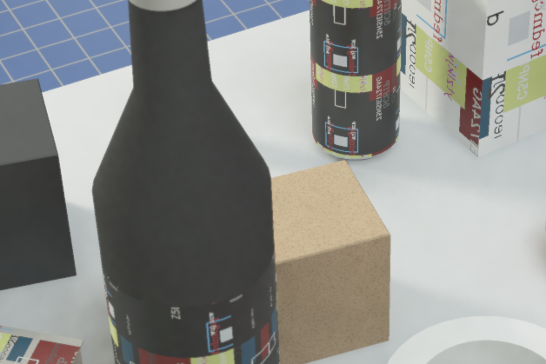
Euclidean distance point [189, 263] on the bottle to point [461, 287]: 27.5 centimeters
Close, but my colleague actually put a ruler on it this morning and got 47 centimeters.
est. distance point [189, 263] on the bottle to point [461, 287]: 47 centimeters
